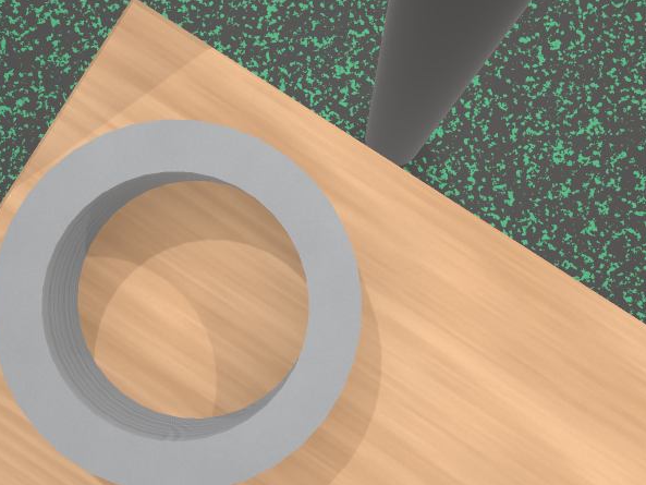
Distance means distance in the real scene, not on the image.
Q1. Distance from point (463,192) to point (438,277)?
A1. 831 mm

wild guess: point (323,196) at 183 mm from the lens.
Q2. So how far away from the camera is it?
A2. 176 mm

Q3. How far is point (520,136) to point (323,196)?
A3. 896 mm

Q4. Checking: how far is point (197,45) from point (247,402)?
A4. 115 mm

